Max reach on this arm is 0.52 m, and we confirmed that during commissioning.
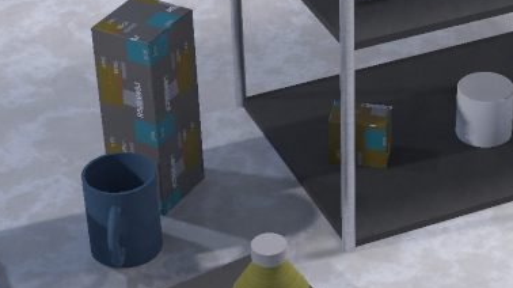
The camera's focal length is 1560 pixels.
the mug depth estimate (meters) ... 1.49
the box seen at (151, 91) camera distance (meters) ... 1.51
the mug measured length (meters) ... 0.11
